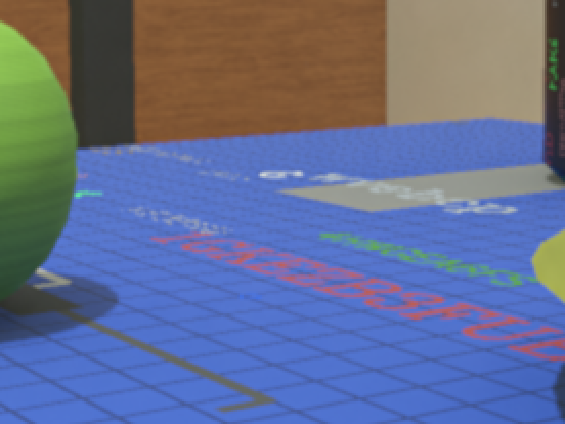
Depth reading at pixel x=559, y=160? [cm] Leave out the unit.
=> 46.5
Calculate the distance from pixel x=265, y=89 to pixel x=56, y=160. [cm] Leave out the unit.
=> 412.7
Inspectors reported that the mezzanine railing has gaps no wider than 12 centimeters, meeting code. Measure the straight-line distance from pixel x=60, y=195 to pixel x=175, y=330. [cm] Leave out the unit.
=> 3.4
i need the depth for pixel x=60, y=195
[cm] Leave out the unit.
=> 27.9
